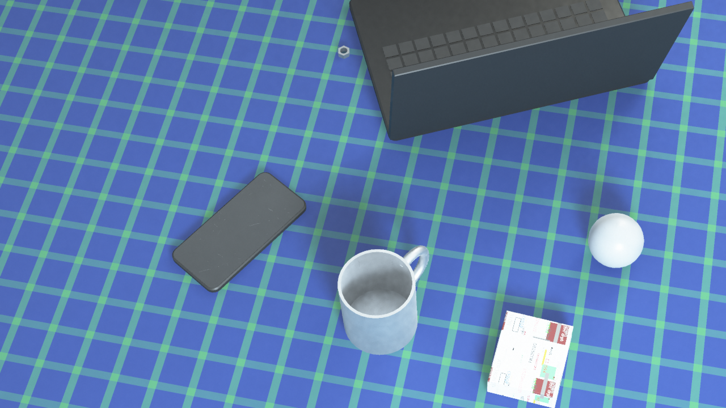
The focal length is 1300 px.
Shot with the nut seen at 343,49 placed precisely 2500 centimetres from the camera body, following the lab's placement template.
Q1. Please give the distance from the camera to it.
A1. I think there's been a mix-up: it looks like 152 centimetres, not 2500 centimetres.

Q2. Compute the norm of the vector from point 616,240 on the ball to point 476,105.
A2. ~22 centimetres.

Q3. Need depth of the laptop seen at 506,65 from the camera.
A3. ~131 centimetres.

